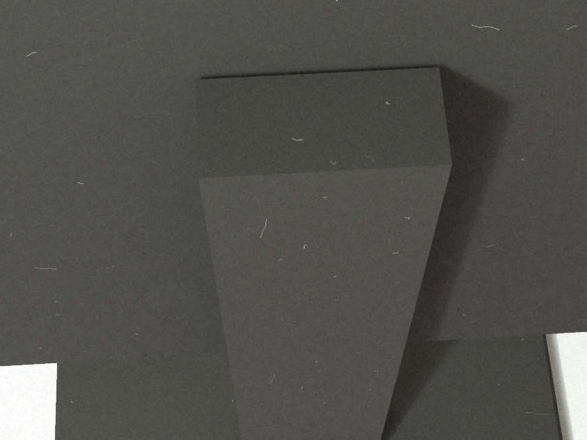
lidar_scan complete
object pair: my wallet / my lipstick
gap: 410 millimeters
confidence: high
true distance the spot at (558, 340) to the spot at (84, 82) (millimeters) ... 328
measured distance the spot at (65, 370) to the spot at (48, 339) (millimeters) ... 106
